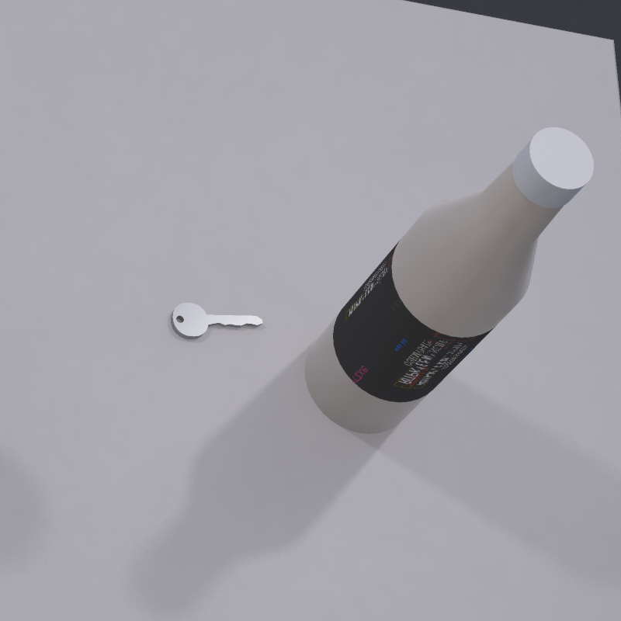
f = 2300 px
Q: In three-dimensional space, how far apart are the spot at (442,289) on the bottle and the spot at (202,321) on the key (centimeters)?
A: It's about 16 centimeters.
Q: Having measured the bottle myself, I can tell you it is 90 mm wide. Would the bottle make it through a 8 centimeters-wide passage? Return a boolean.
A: False
